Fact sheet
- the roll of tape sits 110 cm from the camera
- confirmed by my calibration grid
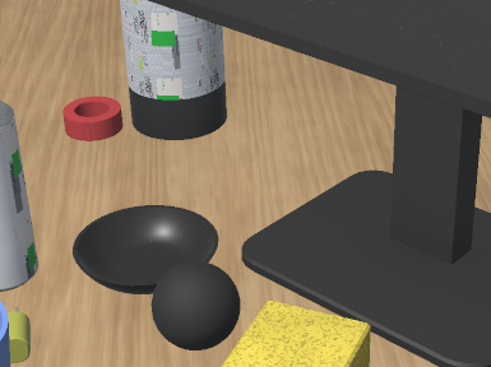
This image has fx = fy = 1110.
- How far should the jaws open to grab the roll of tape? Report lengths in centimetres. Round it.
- Approximately 6 cm.
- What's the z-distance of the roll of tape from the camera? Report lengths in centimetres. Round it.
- 110 cm.
